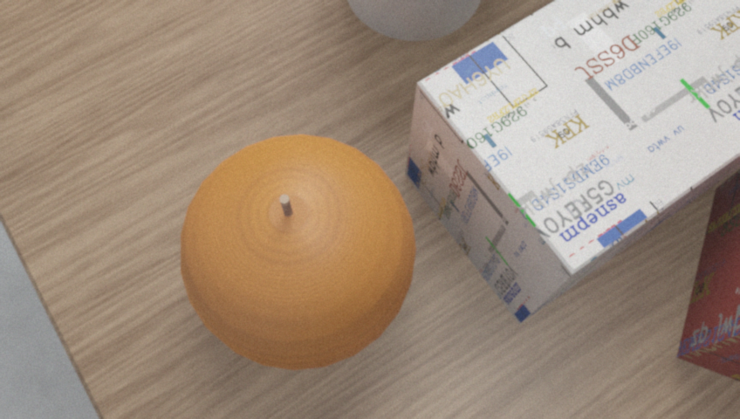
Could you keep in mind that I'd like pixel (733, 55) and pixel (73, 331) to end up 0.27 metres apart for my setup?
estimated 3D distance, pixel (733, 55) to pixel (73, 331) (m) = 0.235
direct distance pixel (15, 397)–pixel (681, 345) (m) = 0.899
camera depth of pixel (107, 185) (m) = 0.261
